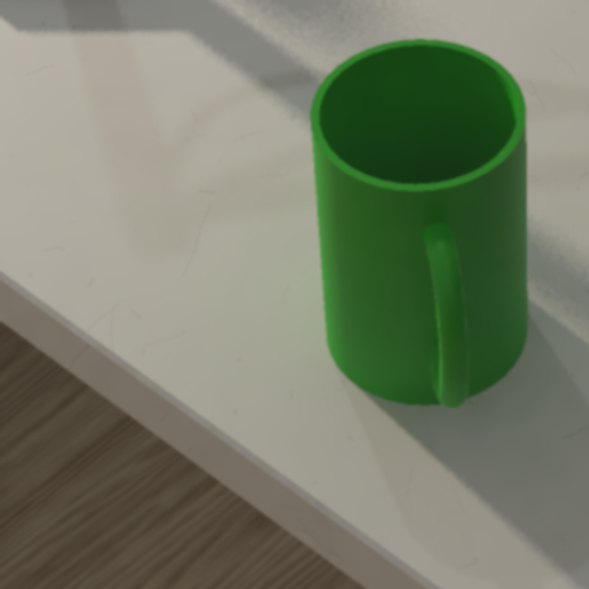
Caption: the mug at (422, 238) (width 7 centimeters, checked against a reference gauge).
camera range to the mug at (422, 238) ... 108 centimeters
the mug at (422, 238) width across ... 7 centimeters
